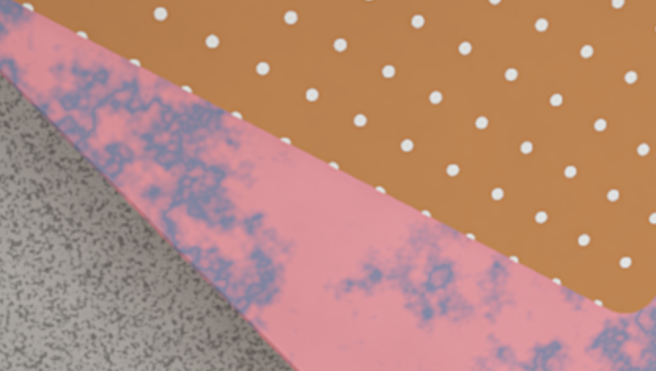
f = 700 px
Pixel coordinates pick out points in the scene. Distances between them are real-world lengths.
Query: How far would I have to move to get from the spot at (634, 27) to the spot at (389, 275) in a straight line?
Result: 14.4 centimeters
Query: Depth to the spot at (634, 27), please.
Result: 30.3 centimeters
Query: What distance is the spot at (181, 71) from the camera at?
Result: 27.1 centimeters
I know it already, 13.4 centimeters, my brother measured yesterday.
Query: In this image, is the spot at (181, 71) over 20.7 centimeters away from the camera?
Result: nope
